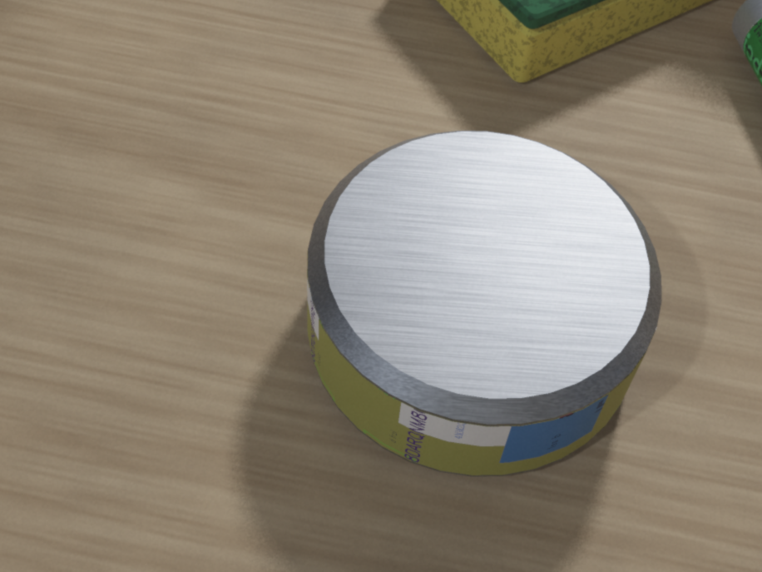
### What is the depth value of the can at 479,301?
about 23.5 cm

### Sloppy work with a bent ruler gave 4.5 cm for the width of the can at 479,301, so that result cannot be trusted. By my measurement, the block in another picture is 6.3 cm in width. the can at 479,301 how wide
about 8.2 cm

